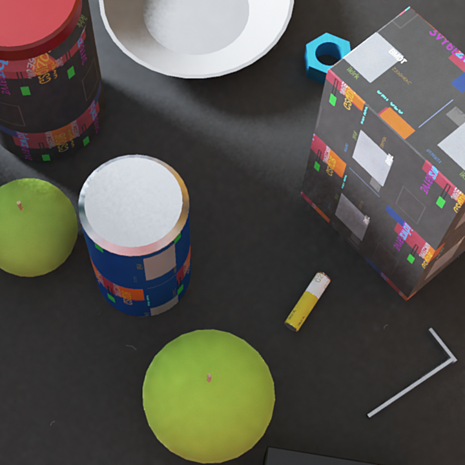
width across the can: 0.064 metres.
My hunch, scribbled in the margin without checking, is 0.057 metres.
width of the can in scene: 0.064 metres.
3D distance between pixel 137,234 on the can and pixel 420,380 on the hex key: 0.223 metres.
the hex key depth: 0.668 metres.
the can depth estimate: 0.588 metres.
